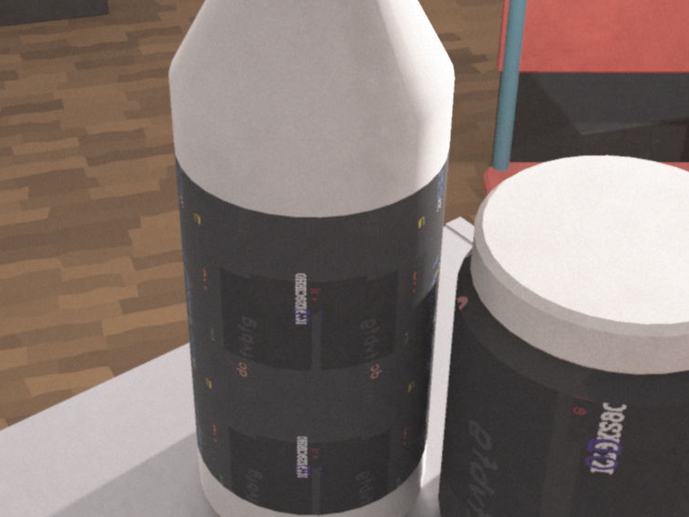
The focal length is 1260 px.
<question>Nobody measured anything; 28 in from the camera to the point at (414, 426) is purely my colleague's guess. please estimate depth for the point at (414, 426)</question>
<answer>~13.7 in</answer>
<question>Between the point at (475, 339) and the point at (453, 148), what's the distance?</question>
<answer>~109.4 in</answer>
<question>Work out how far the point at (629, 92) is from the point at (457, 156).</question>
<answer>~21.4 in</answer>
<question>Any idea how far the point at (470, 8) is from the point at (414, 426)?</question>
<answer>~134.8 in</answer>
